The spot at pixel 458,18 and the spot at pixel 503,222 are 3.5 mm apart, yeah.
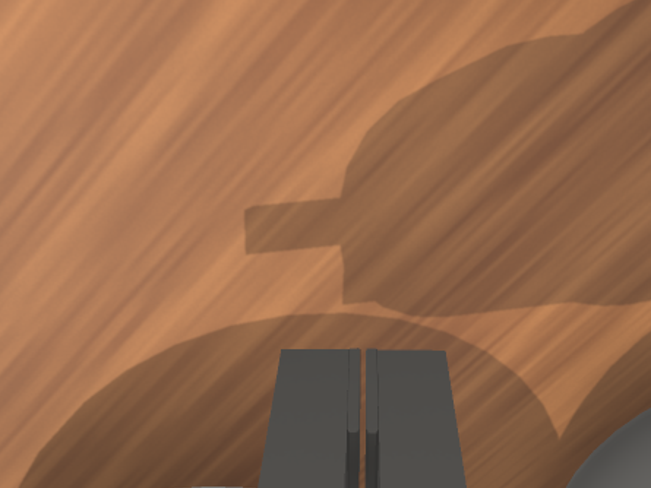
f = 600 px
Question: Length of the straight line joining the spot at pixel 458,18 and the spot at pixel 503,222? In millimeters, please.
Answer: It looks closer to 49 mm, so I'd double-check that 3.5 mm.

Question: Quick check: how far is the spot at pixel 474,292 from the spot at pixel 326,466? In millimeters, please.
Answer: 69 mm.

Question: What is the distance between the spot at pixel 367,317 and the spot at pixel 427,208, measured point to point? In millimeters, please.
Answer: 32 mm.

